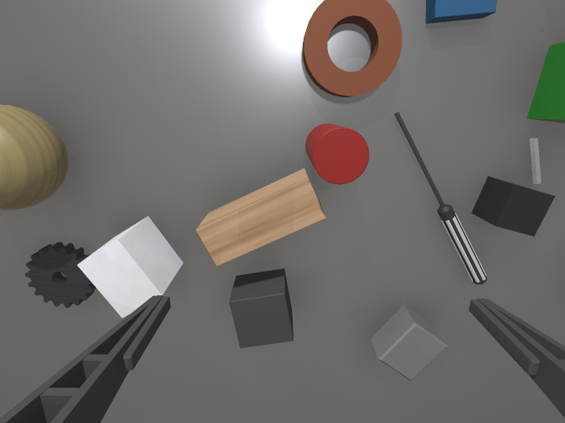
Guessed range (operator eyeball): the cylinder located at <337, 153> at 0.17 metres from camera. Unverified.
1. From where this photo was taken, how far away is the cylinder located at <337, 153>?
0.188 metres
